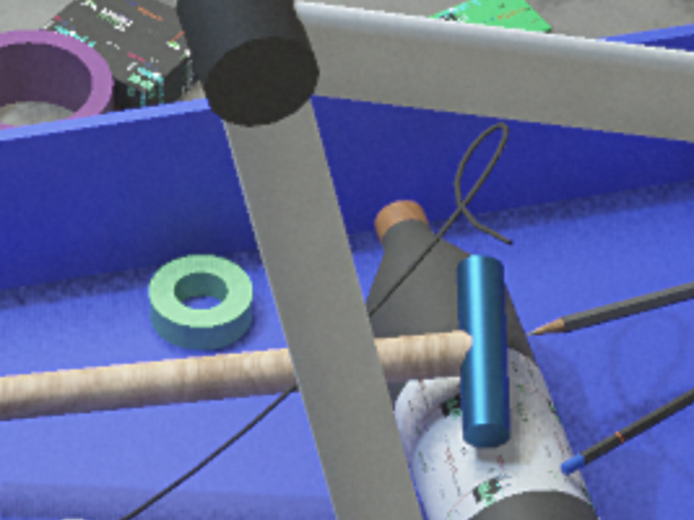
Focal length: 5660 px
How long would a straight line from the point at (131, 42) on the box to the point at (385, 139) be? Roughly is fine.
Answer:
Approx. 0.2 m.
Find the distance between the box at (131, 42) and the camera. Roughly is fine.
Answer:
Approx. 3.4 m.
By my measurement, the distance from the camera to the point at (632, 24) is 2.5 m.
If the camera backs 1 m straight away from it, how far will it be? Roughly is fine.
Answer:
3.5 m.
